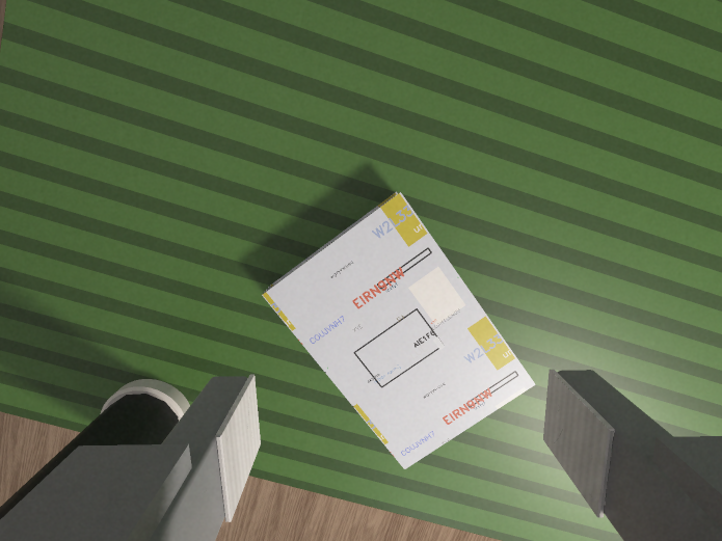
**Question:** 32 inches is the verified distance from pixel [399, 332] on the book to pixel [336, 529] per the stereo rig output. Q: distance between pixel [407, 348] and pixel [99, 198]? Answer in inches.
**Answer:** roughly 9 inches

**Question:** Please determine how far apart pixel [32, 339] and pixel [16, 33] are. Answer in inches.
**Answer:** roughly 8 inches

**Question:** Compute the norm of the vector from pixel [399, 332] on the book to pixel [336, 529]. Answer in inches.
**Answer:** 32 inches

